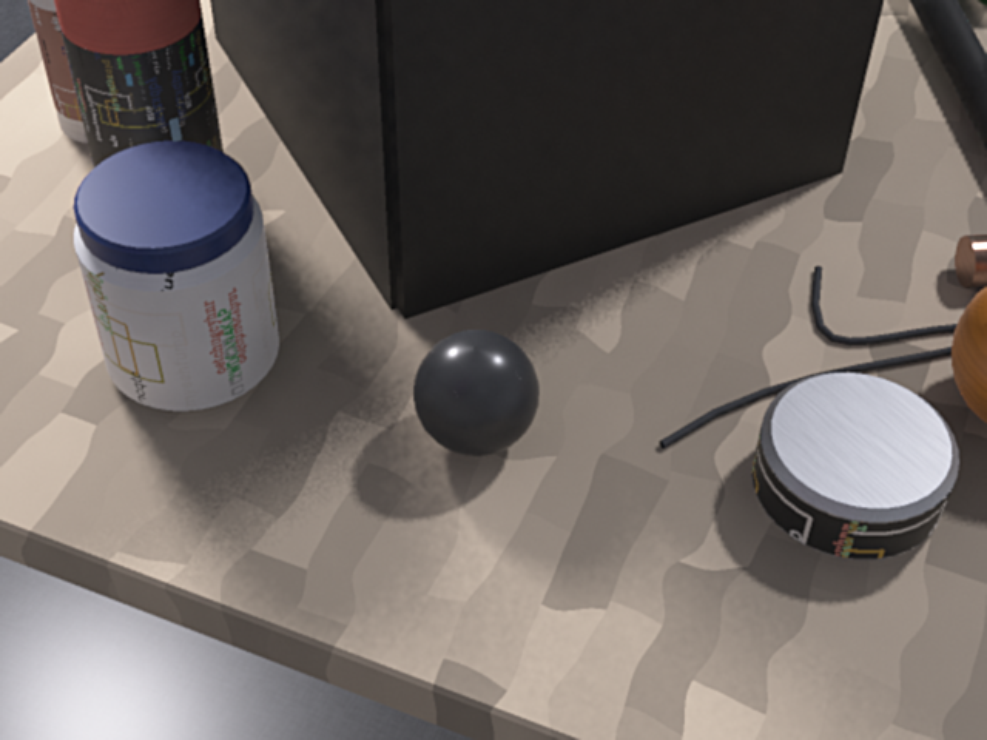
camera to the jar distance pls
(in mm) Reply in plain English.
The distance from the camera to the jar is 610 mm.
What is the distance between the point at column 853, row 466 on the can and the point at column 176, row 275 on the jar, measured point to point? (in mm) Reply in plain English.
In the real scene, the point at column 853, row 466 on the can and the point at column 176, row 275 on the jar are separated by 298 mm, point to point.
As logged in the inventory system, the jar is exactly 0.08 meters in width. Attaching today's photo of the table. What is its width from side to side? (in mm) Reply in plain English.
The span of the jar from edge to edge is 80 mm.
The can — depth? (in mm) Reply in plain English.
The range from the camera to the can is 611 mm.
